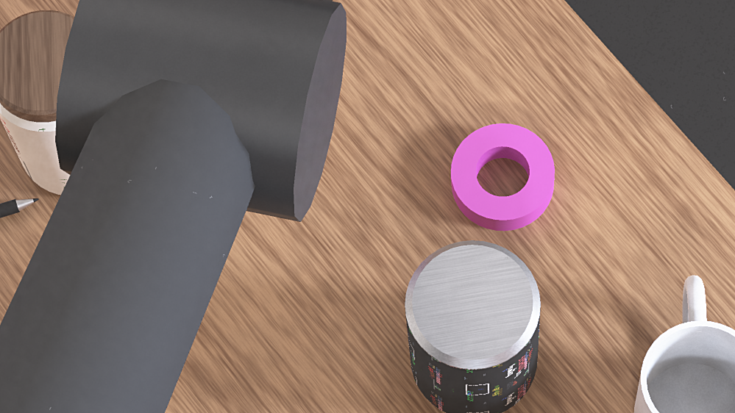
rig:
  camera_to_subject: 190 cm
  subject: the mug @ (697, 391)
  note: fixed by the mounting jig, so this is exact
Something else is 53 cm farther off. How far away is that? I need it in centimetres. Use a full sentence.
That comes to 243 cm.
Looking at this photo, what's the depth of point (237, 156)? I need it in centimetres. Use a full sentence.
The z-distance from the camera to point (237, 156) is 141.8 cm.
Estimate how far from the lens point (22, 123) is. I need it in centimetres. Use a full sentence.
The range from the camera to point (22, 123) is 184.9 cm.
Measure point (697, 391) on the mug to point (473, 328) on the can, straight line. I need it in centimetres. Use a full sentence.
Going straight from point (697, 391) on the mug to point (473, 328) on the can covers 21.3 cm.
